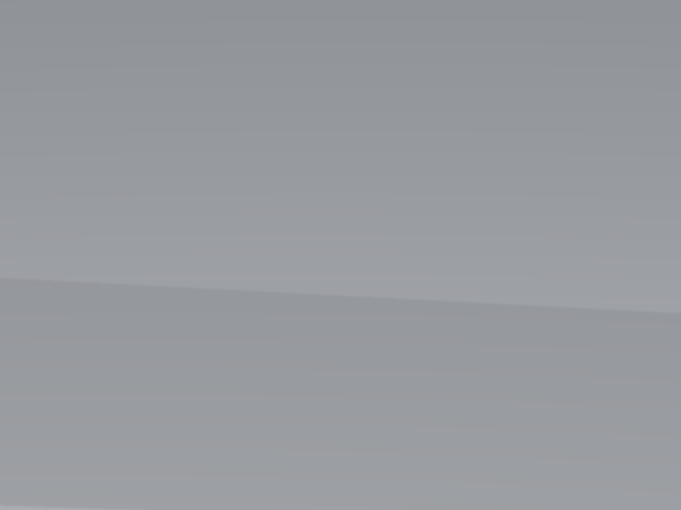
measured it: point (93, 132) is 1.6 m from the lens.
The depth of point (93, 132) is 1.6 m.
